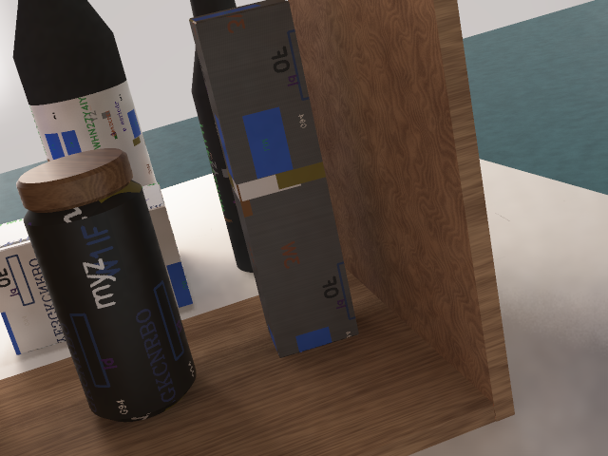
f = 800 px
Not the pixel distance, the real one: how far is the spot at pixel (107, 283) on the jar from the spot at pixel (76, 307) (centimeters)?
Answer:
About 2.1 centimeters apart.
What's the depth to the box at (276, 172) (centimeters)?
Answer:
Approximately 41.3 centimeters.
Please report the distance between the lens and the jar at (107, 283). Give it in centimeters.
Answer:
About 38.4 centimeters.
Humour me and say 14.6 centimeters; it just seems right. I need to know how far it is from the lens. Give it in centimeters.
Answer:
Close to 38.4 centimeters.
